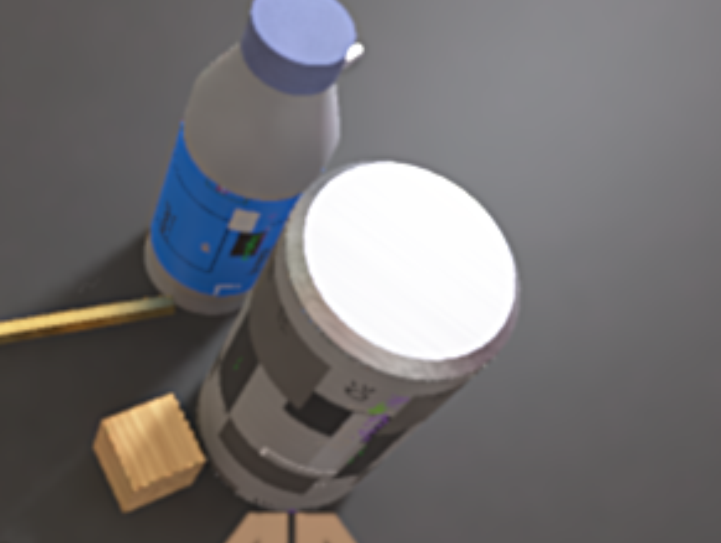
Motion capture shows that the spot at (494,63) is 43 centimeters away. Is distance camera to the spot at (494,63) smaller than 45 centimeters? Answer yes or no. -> Yes.
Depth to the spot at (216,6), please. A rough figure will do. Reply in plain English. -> Depth: 39 centimeters.
